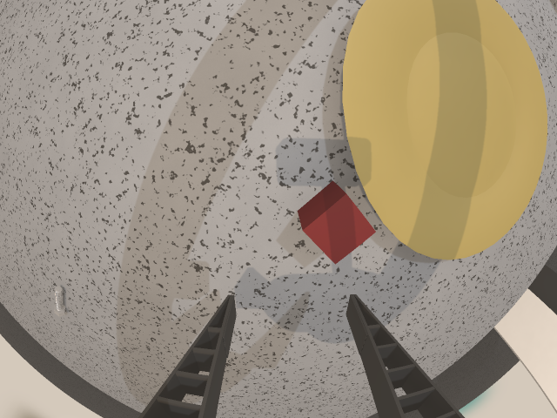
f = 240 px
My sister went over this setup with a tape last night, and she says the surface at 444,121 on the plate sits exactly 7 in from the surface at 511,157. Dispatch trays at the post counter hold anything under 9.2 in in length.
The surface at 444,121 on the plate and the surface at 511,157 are 7 in apart.
